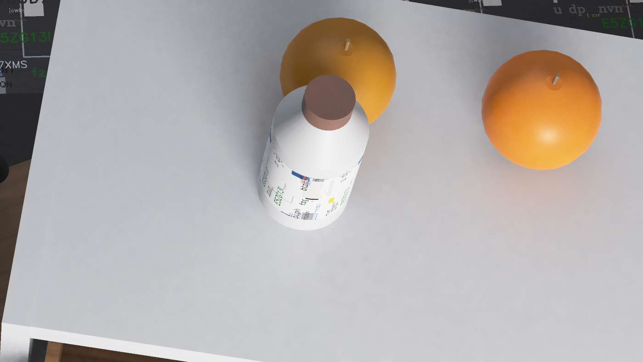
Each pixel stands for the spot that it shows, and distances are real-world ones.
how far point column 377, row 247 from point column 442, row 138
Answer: 0.09m.
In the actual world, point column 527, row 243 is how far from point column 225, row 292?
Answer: 0.19m.
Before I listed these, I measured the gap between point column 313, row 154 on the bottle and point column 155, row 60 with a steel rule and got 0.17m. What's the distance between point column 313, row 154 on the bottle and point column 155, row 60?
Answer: 0.17m.
